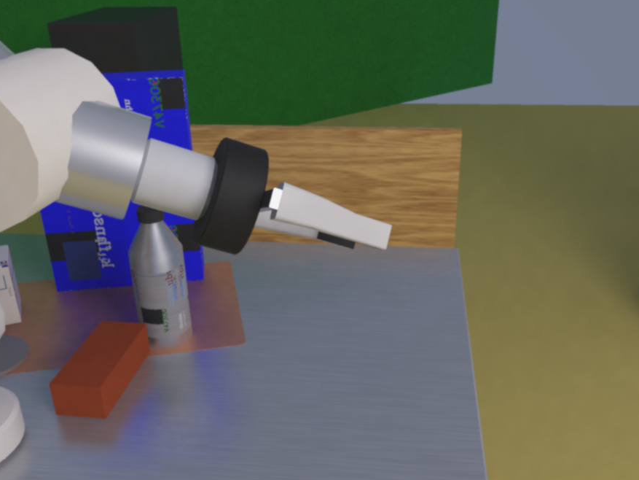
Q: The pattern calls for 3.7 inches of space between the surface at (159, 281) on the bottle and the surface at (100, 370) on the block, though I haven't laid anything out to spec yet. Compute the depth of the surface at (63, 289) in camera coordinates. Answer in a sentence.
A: The camera is separated from the surface at (63, 289) by 38.1 inches.
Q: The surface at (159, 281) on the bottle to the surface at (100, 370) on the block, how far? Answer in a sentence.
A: The distance from the surface at (159, 281) on the bottle to the surface at (100, 370) on the block is 4.8 inches.
